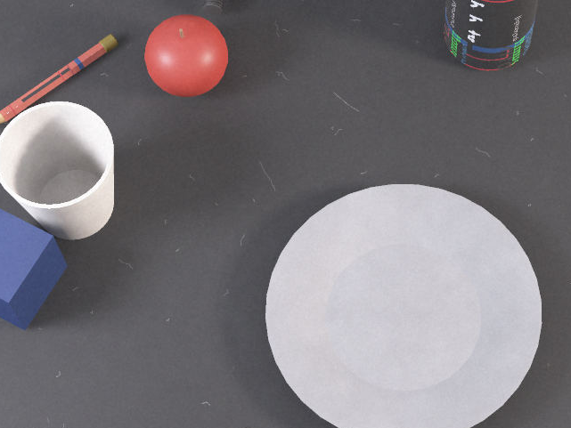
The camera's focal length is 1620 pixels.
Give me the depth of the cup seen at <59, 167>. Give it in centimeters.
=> 127
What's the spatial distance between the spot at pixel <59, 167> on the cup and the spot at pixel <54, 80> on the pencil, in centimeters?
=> 7.8
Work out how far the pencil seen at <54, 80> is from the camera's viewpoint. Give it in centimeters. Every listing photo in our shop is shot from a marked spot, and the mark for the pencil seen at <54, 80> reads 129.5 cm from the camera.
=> 129.5
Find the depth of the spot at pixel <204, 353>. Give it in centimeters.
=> 120.6
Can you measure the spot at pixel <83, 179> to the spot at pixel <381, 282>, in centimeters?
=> 24.6
